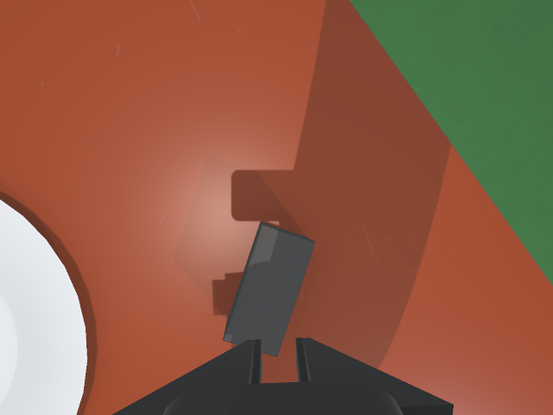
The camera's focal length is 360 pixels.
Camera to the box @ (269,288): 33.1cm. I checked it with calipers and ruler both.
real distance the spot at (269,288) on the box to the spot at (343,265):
10.4cm
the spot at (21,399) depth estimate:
36.3cm
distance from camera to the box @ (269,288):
33.1cm
